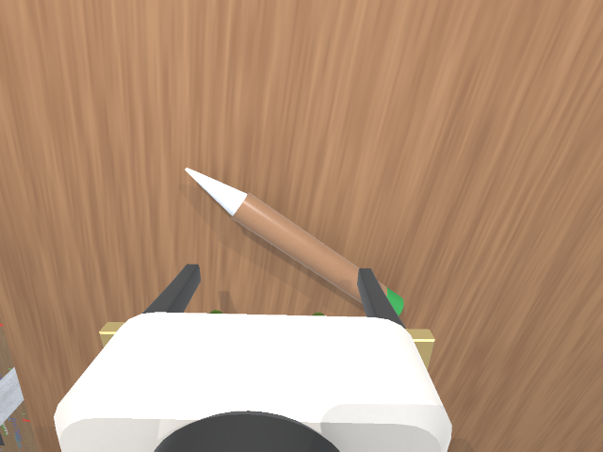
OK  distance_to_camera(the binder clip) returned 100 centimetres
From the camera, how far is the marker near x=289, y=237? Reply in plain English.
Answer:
Around 16 centimetres.
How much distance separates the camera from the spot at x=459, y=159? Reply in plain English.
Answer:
Looks like 15.8 centimetres.
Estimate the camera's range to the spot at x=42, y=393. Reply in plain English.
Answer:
23.3 centimetres or so.
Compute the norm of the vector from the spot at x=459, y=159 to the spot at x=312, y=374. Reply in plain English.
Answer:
That's roughly 13.5 centimetres.
